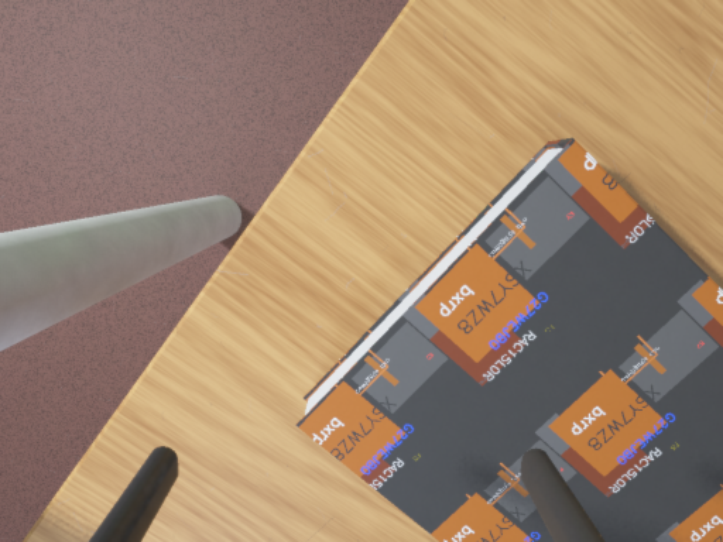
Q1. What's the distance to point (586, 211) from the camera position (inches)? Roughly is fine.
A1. 7 in.

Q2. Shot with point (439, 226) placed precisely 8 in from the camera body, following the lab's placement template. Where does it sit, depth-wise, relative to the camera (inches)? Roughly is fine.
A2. 8 in.

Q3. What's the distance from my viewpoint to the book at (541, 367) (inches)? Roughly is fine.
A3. 7 in.

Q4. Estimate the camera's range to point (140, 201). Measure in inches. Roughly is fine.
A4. 41 in.

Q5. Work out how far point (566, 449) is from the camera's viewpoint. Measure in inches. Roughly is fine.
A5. 8 in.

